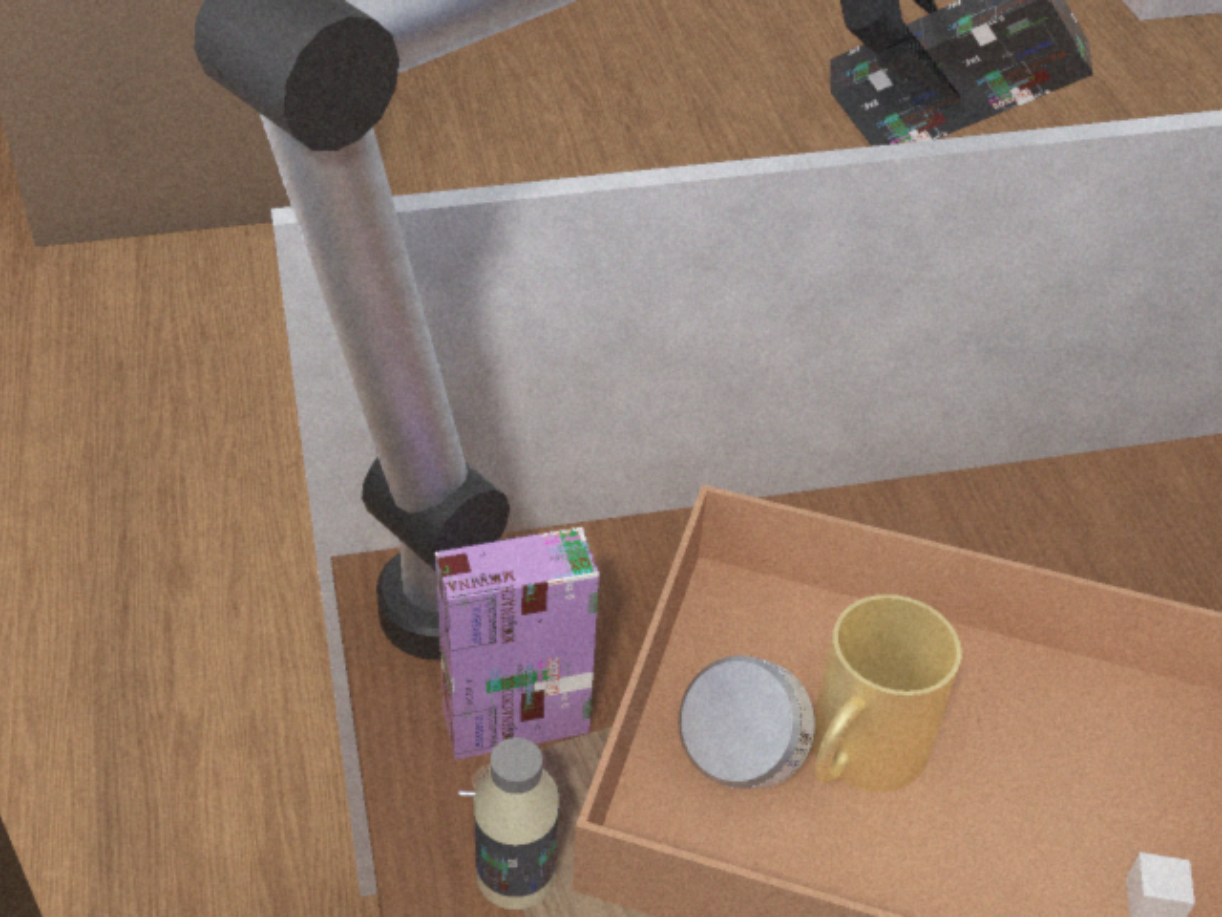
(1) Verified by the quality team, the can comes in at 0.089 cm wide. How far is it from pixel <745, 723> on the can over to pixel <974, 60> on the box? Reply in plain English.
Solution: Straight line: 0.549 meters.
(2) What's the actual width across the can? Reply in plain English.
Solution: About 0.089 meters, going by the photo. Is 0.089 cm a typo?
